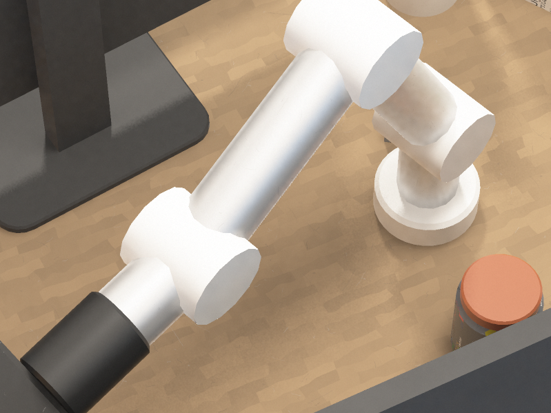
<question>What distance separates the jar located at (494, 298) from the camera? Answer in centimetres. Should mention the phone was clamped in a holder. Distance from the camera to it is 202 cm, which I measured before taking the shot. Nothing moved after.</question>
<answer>202 cm</answer>
